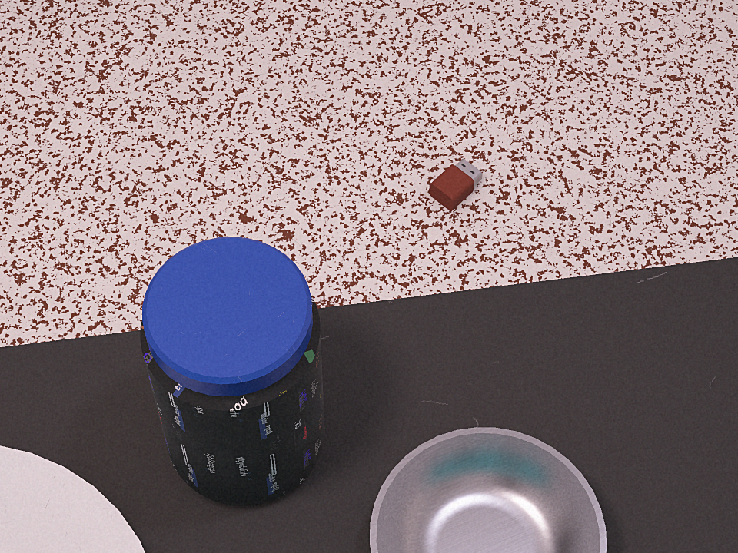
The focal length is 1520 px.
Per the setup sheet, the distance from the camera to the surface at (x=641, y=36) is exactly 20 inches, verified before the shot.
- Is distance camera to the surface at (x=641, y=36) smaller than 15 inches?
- no
